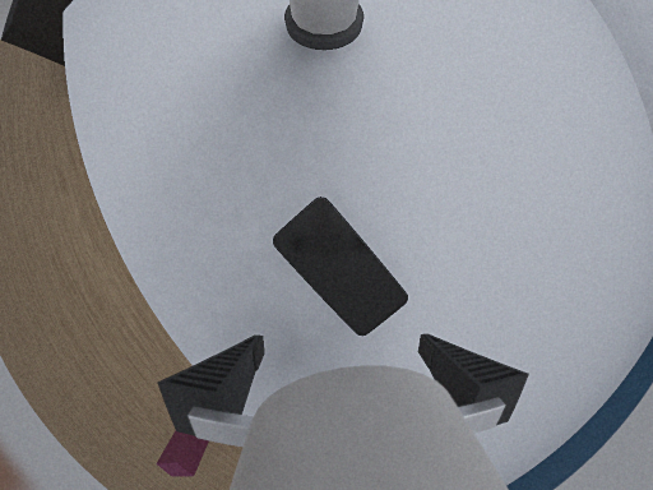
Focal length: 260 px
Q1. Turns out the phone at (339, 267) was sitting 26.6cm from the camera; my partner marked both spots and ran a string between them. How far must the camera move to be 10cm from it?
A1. 16.6cm

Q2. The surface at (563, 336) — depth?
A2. 30.2cm

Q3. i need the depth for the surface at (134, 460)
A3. 121.3cm

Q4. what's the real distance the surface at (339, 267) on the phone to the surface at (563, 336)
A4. 42.9cm

